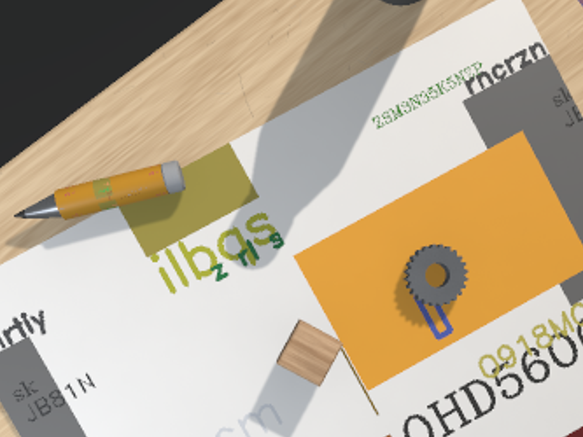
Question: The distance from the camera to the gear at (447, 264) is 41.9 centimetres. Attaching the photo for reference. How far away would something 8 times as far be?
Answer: 335.2 centimetres

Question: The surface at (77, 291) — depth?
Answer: 42.5 centimetres

